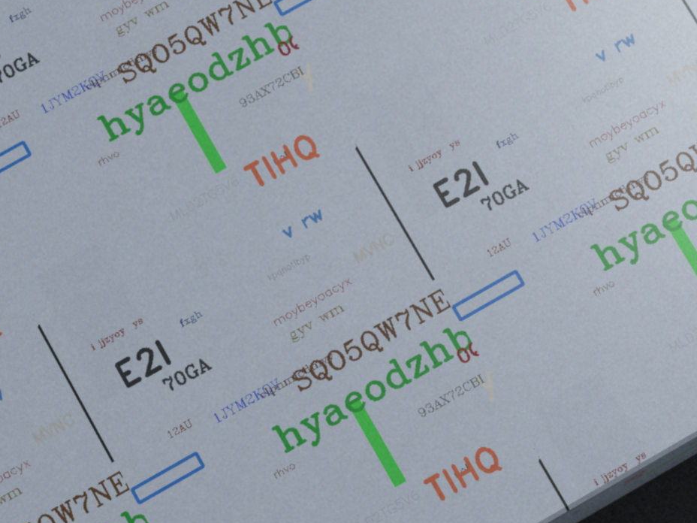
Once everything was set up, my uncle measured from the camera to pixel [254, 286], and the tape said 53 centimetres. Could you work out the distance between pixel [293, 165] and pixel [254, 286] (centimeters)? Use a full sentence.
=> The 3D distance between pixel [293, 165] and pixel [254, 286] comes to 3 centimeters.
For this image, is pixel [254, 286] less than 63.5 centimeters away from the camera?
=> Yep.
